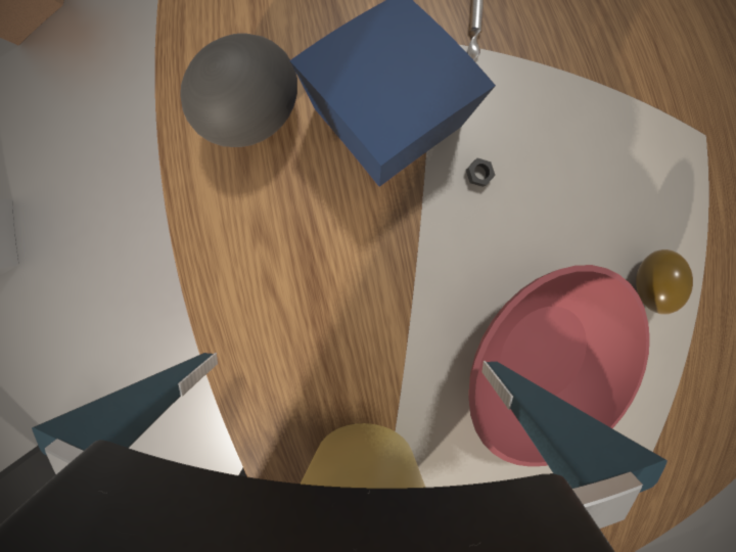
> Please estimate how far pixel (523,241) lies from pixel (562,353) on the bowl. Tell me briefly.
Somewhere around 0.071 m.
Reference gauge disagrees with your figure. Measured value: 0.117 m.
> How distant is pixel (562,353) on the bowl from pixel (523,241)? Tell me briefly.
I get 0.117 m.
